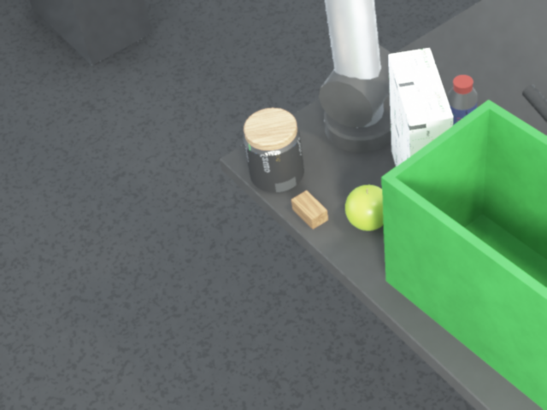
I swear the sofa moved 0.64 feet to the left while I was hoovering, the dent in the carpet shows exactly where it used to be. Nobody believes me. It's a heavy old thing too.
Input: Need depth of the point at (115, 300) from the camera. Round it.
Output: Around 8 feet.
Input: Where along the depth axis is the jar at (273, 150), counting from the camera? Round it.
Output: Around 5 feet.
